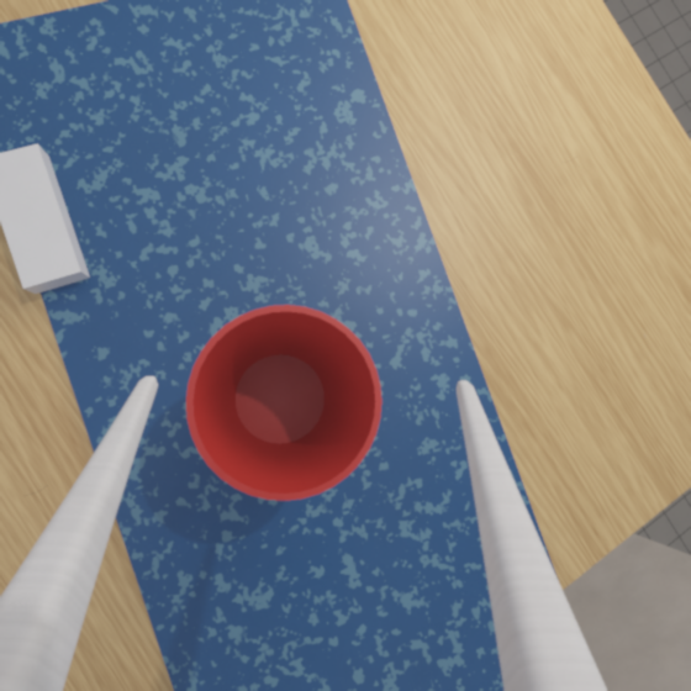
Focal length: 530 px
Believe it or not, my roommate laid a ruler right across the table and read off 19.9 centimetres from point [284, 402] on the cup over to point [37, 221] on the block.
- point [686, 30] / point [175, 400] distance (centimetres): 158.1
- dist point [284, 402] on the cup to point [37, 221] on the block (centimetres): 19.9
